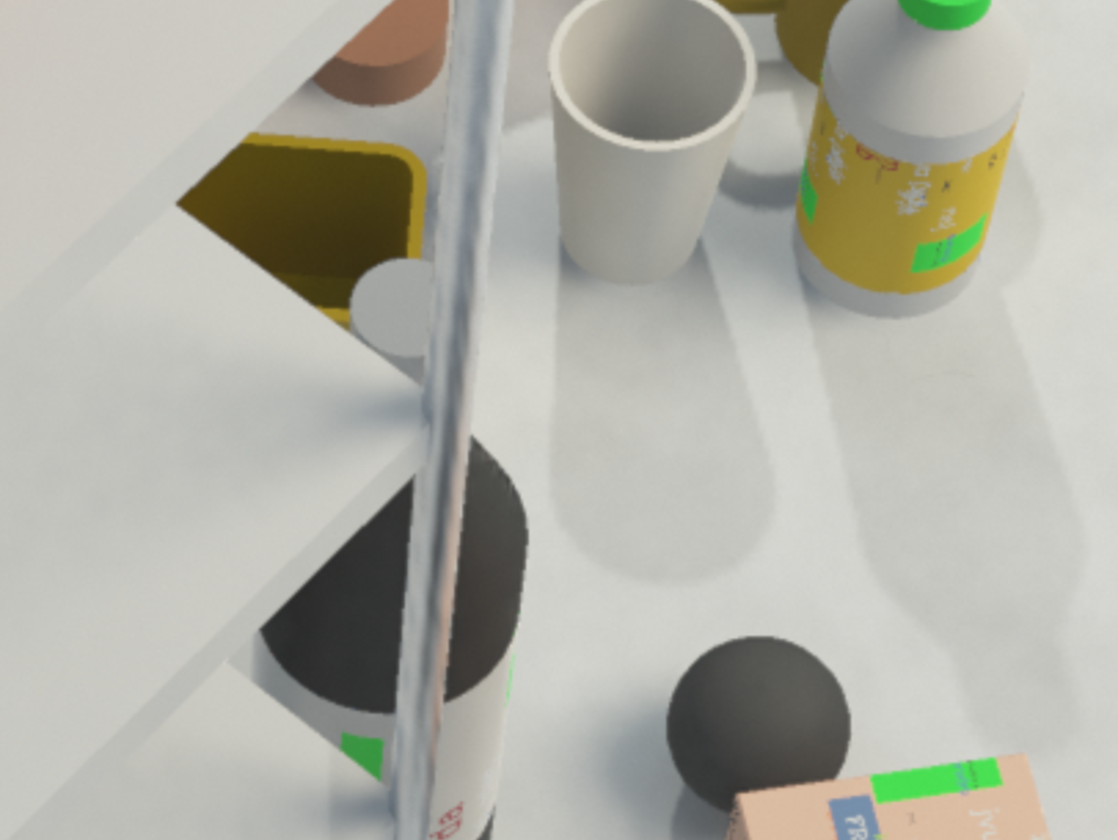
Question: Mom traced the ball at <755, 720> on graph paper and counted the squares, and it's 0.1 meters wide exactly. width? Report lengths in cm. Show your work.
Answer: Real size ≈ 10.0 cm (given)
No estimate is needed, so the answer is 10.0 cm.
